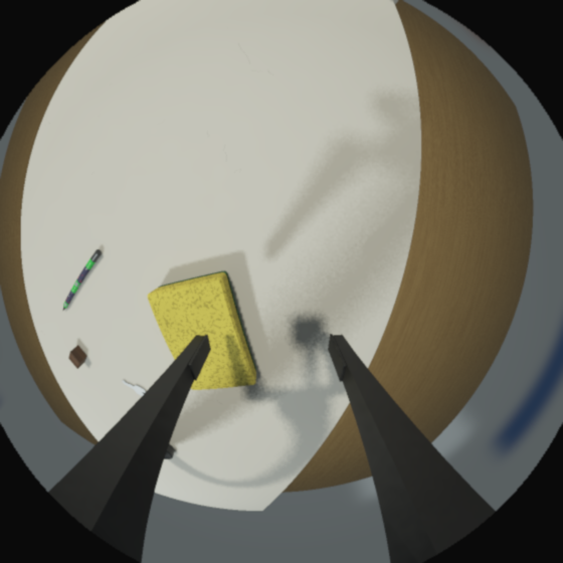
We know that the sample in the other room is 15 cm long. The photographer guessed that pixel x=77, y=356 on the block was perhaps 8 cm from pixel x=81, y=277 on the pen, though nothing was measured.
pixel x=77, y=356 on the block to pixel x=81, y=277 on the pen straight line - 13 cm.
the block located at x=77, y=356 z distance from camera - 16 cm.
